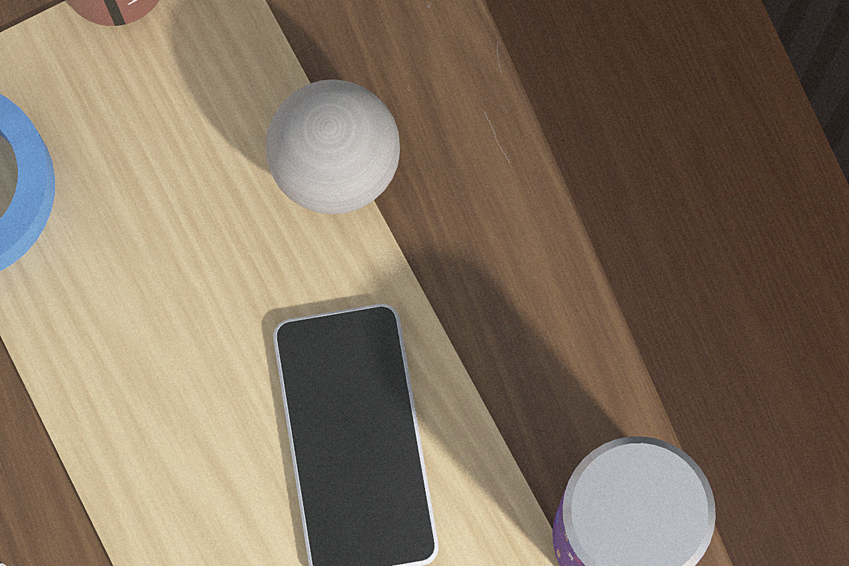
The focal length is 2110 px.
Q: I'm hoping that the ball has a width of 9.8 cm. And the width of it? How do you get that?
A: Depth ≈ 112.2 cm
Edges: (277, 110), (388, 184)
Apparent size = √((388 - 277)² + (184 - 110)²) = 133 px
True size = depth × apparent size / focal length = 112.2 × 133 / 2110 = 7.1 cm
